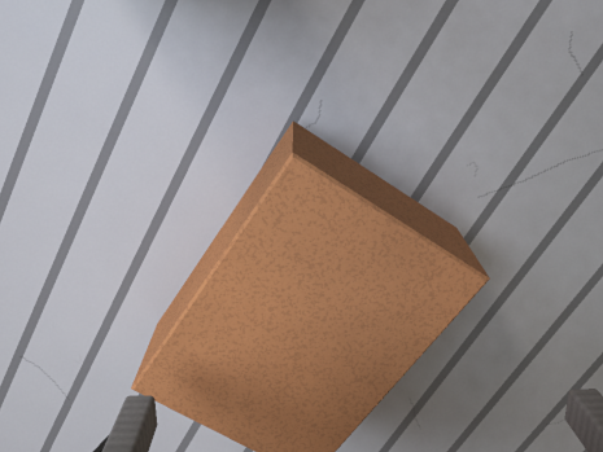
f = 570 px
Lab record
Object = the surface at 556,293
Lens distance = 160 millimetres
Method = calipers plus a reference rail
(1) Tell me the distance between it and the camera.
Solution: 160 millimetres
